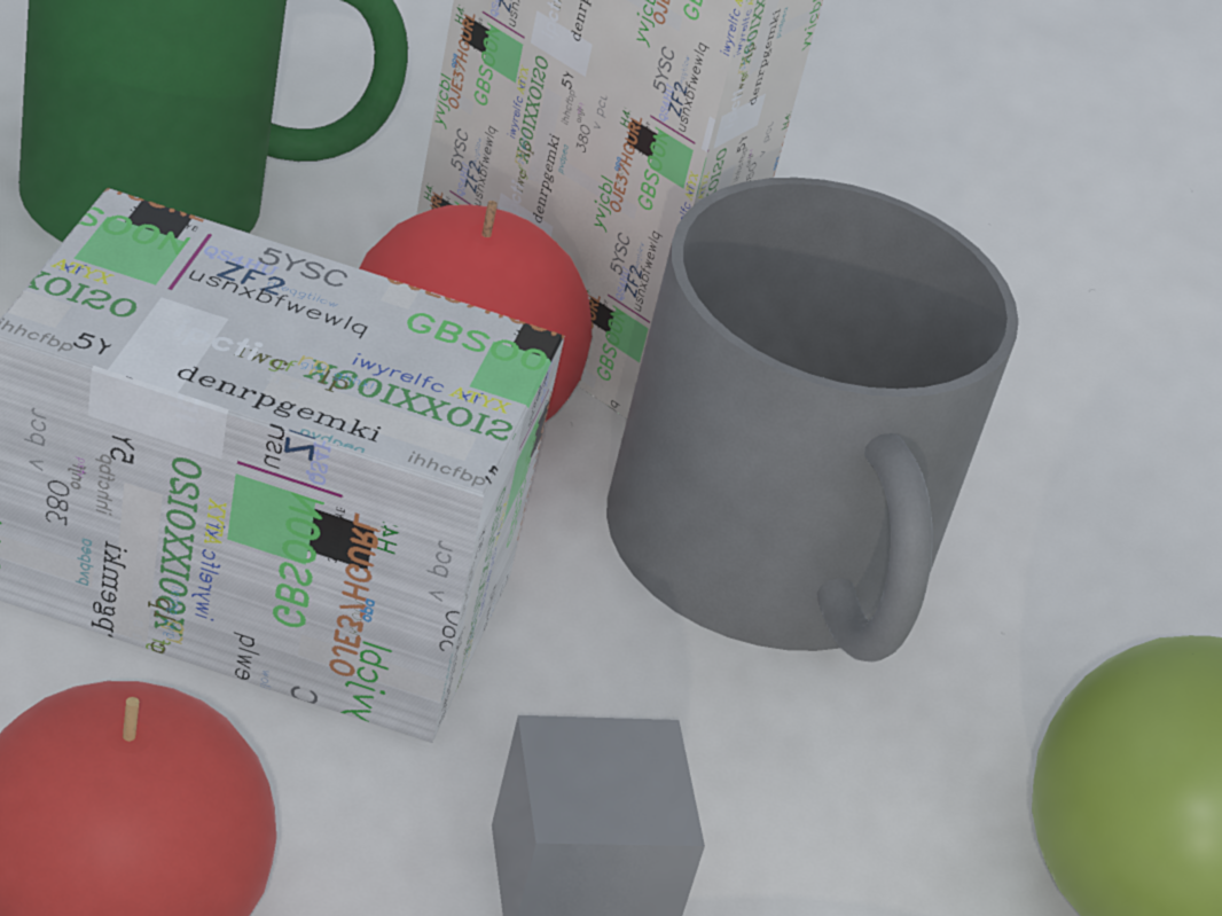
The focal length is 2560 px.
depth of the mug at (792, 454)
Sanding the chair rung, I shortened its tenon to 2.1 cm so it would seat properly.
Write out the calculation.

True size ~ 8.8 cm
Opposite edges: (640, 370), (971, 460)
Apparent size = sqrt((971 - 640)**2 + (460 - 370)**2) = 343 px
Depth = focal length * true size / apparent size = 2560 * 8.8 / 343 = 65.7 cm
